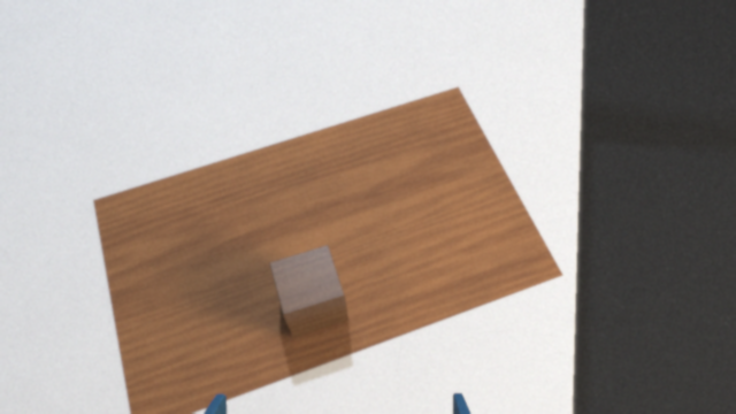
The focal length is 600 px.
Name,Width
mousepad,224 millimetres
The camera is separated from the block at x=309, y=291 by 418 millimetres.
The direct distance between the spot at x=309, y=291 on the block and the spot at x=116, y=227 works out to 201 millimetres.
